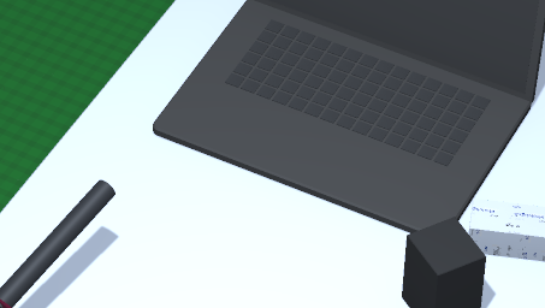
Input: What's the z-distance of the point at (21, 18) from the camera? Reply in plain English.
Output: It's roughly 4.72 m from the lens.
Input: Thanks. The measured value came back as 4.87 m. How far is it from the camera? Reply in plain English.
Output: 4.87 m from the camera.
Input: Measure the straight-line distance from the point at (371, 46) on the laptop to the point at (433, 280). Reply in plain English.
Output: Straight line: 0.42 m.
